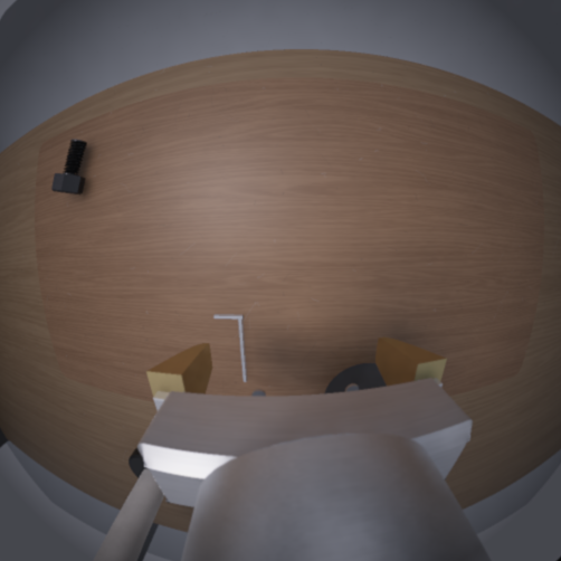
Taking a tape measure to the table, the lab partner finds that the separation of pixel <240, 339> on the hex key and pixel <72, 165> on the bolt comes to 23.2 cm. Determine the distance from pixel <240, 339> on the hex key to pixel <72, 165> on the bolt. 23.2 cm
